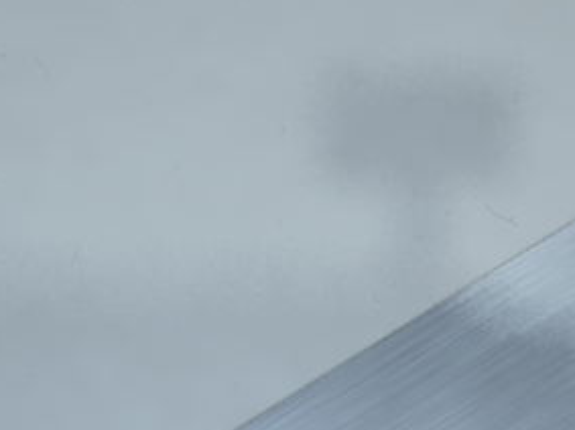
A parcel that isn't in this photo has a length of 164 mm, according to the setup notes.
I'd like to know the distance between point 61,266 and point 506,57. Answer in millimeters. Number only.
188
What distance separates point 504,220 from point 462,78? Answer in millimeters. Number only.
57
